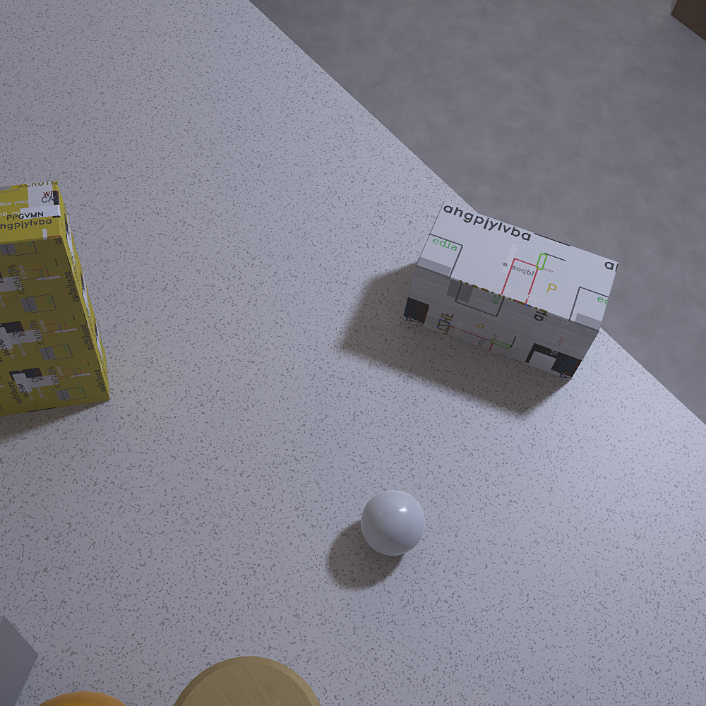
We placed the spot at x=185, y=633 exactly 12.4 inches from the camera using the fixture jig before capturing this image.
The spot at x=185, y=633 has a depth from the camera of 12.4 inches.
